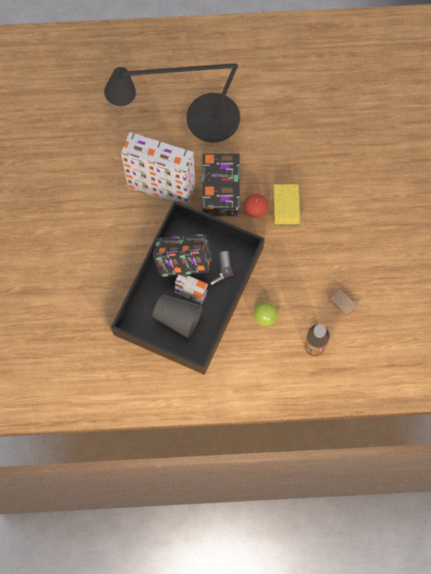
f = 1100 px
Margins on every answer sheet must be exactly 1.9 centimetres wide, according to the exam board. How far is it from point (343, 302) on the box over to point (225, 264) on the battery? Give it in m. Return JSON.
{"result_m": 0.32}
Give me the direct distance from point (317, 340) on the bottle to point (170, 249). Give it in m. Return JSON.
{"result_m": 0.43}
